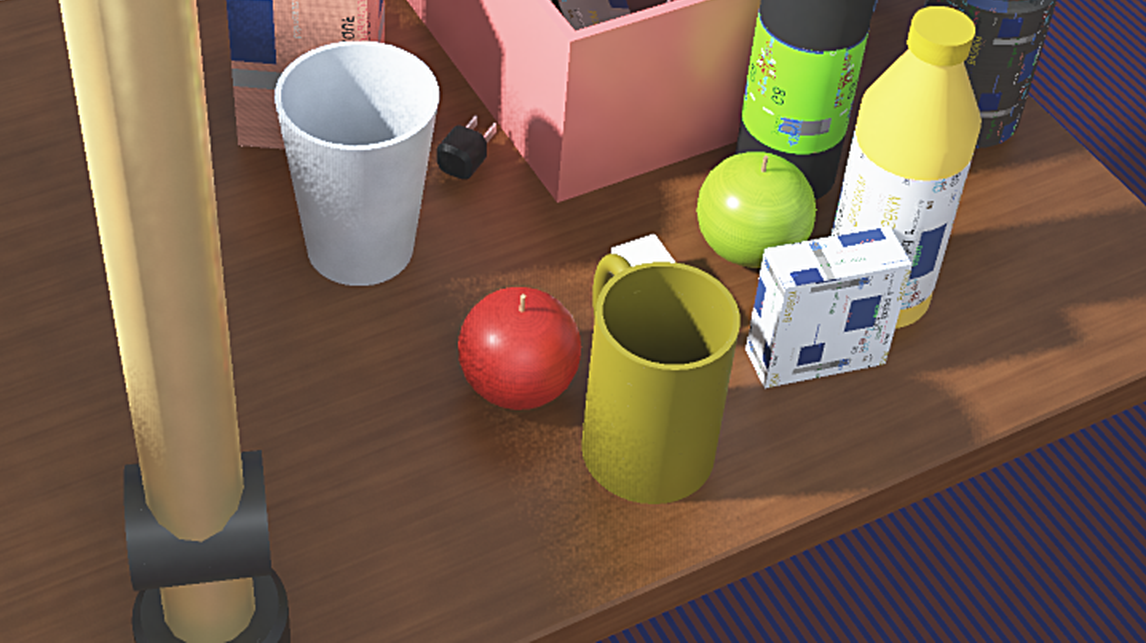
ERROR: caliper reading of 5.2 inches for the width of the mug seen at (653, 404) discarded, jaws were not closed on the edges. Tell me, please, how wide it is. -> 2.5 inches
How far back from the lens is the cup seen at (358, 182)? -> 36.8 inches
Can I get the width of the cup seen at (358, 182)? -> 2.9 inches
